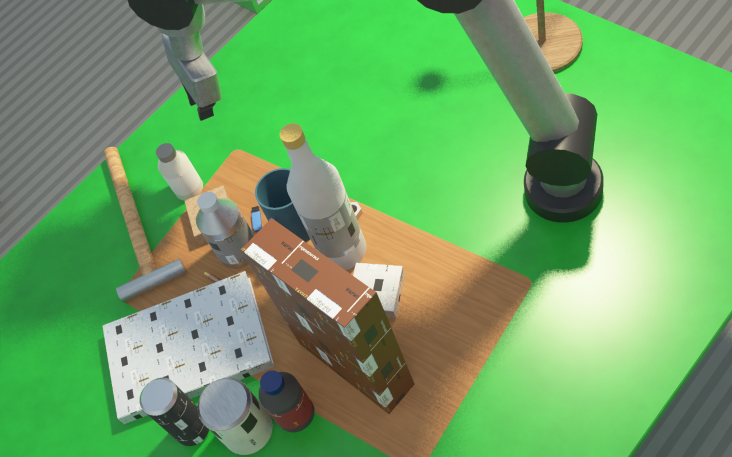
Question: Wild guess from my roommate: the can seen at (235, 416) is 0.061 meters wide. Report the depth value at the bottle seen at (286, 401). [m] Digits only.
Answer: 1.209

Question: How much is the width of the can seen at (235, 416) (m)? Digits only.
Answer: 0.071

